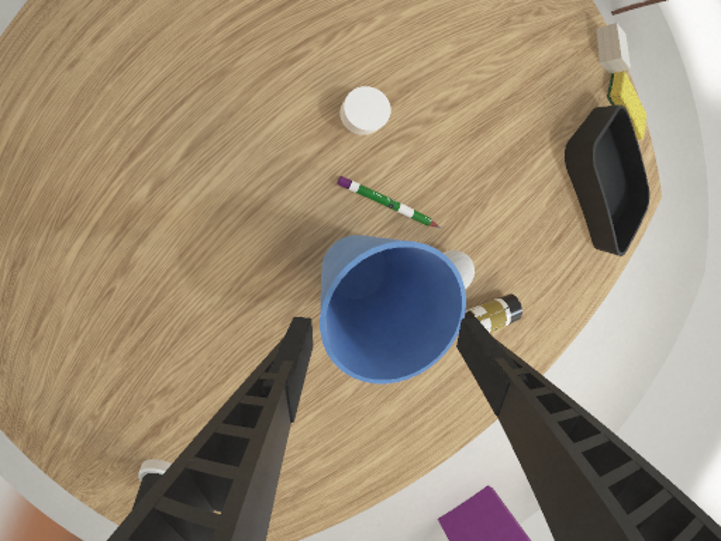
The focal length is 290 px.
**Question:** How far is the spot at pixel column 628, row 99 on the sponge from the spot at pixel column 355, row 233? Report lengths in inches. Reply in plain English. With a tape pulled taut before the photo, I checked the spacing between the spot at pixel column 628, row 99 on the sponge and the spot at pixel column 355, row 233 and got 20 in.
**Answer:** 20 in

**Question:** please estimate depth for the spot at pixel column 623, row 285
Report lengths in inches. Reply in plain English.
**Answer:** It's 55.1 in away.

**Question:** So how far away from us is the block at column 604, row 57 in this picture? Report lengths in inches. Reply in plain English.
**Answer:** 10 in from the camera.

